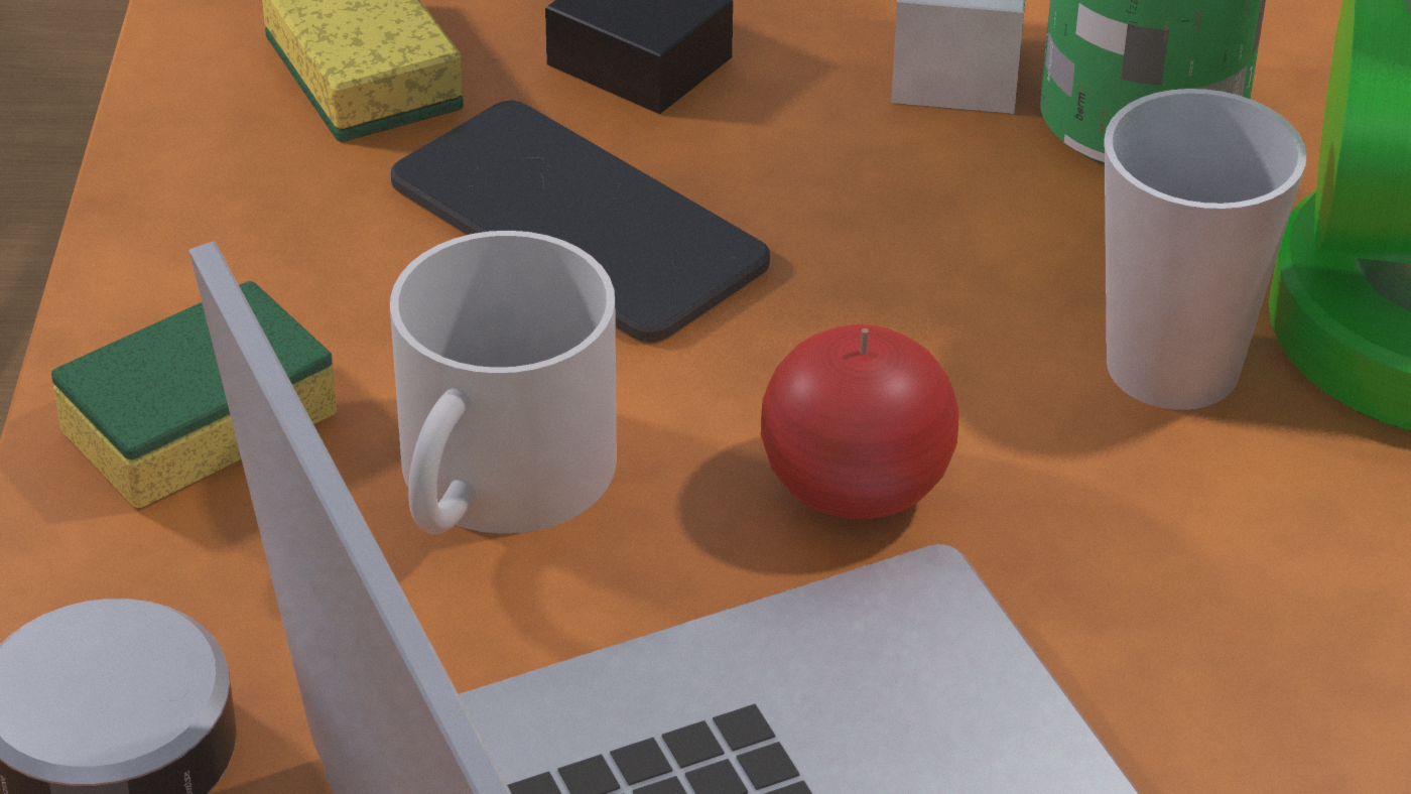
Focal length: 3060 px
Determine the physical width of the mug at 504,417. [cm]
7.9 cm
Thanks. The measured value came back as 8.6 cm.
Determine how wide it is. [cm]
8.6 cm
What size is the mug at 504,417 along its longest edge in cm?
12.2 cm
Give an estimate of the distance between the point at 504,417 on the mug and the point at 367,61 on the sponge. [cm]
29.3 cm
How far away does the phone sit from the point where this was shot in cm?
137.3 cm
